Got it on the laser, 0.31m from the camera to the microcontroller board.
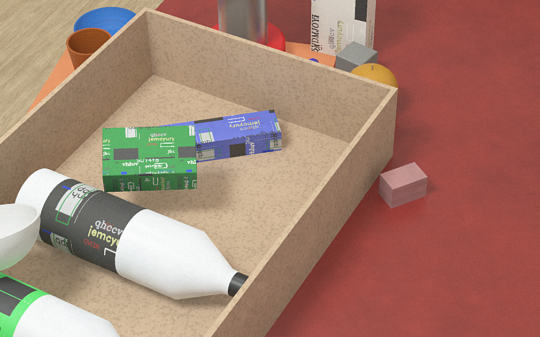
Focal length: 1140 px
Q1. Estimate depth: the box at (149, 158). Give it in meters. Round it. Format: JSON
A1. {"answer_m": 1.4}

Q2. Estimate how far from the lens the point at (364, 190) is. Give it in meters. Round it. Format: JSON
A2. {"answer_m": 1.5}

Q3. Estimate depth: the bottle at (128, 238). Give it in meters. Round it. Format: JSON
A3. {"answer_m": 1.4}

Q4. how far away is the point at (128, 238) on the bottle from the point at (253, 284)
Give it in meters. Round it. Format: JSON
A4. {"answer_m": 0.2}

